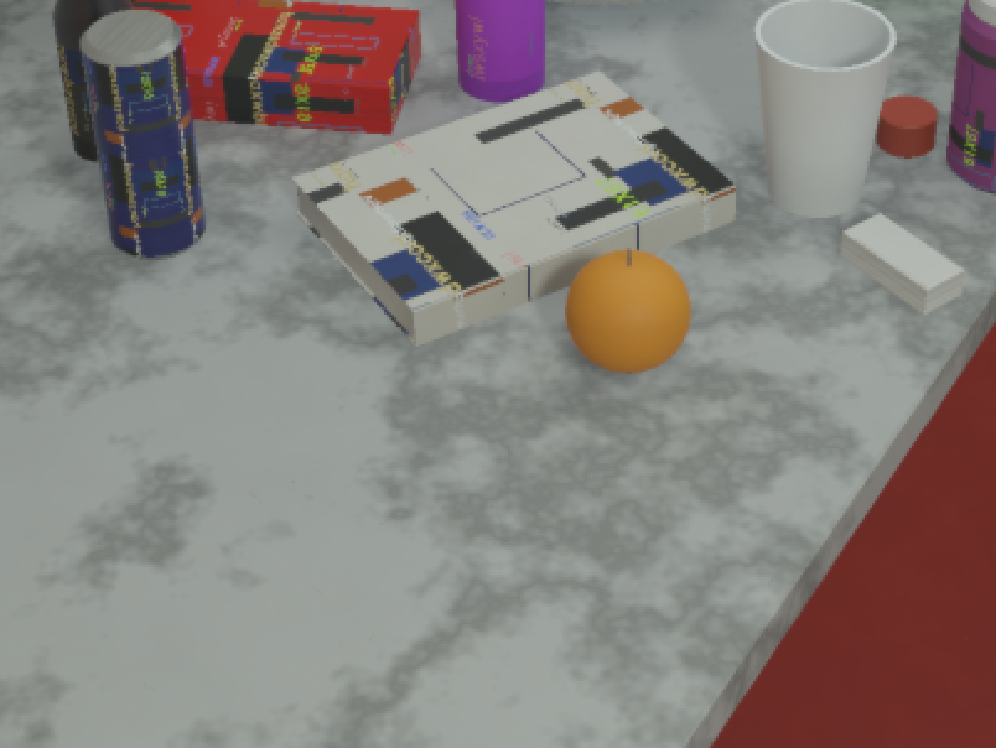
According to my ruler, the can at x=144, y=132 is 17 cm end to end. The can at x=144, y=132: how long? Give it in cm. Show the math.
True size ≈ 17.0 cm, as given
So the length is 17.0 cm.
